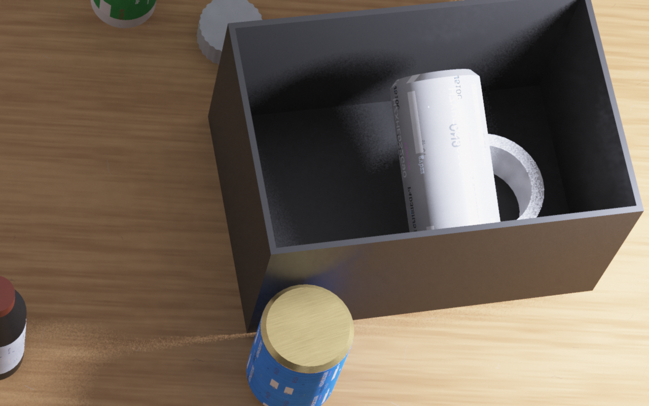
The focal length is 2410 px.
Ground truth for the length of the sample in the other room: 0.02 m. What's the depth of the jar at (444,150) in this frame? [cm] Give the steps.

Actual span: about 12.5 cm
Opposite edges: (433, 72), (454, 226)
Apparent span = sqrt((454 - 433)^2 + (226 - 72)^2) = 155 px
Distance from the camera = focal length * actual span / apparent span = 2410 * 12.5 / 155 = 194.4 cm
